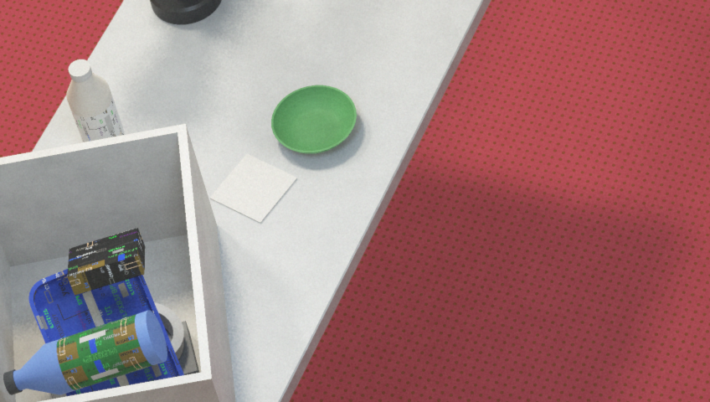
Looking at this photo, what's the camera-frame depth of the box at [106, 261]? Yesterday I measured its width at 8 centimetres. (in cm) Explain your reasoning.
Actual size ≈ 8.0 cm (your figure)
Opposite edges: (67, 273), (144, 249)
Apparent size = √((144 - 67)² + (273 - 249)²) = 81 px
Focal length ≈ 2480 px
Distance from the camera = focal length × actual size / apparent size = 2480 × 8.0 / 81 = 244.9 cm
